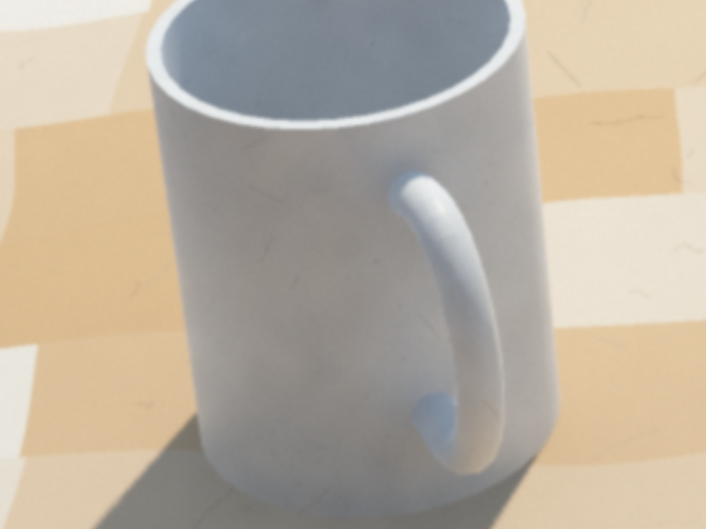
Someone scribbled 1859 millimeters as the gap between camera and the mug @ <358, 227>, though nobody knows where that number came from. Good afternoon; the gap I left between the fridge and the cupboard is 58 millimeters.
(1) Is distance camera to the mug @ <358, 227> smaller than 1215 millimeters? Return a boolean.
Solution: true
